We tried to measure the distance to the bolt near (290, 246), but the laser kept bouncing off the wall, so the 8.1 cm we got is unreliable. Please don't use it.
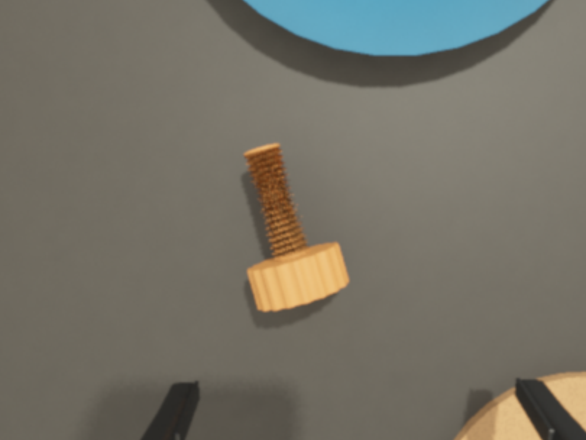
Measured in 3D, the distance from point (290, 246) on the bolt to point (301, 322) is 3.3 cm.
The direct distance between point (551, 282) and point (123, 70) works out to 15.9 cm.
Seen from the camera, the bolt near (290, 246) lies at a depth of 15 cm.
